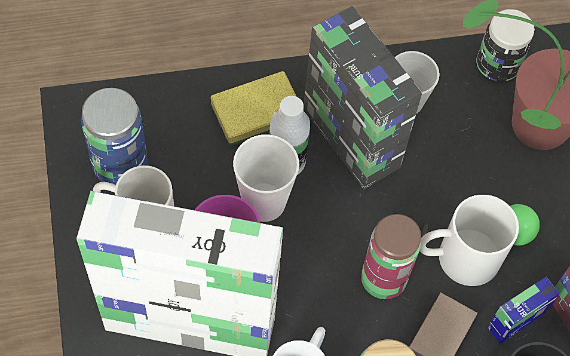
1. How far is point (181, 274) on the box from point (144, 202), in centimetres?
Estimated: 8.8 centimetres.
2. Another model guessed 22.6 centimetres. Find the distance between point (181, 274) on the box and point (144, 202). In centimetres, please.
About 8.8 centimetres, straight-line.
